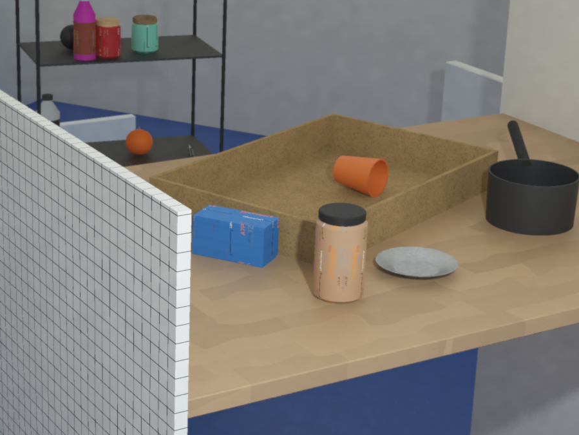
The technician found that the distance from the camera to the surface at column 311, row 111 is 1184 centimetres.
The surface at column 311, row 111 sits 1184 centimetres from the camera.
